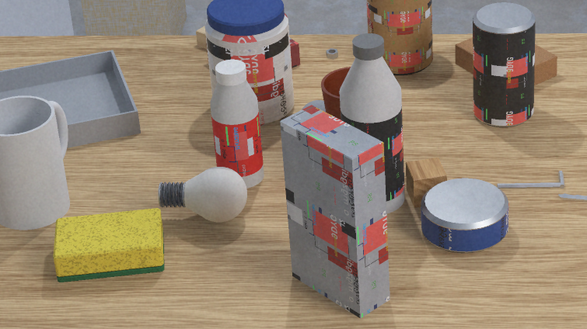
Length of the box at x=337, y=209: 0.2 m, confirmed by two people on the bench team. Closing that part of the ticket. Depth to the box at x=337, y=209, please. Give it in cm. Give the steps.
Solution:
True size = 20.0 cm (from the question)
Edge pixels: (330, 115), (346, 309)
Apparent size = sqrt((346 - 330)^2 + (309 - 115)^2) = 195 px
Focal length: about 1580 px
Depth = focal length * true size / apparent size = 1580 * 20.0 / 195 = 162.1 cm
